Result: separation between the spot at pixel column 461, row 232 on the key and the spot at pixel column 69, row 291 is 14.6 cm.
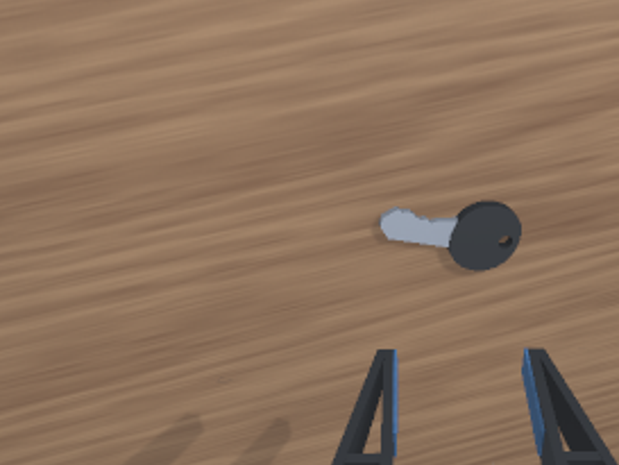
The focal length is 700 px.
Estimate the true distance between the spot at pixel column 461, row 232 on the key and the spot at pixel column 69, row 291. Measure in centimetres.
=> 14.6 cm
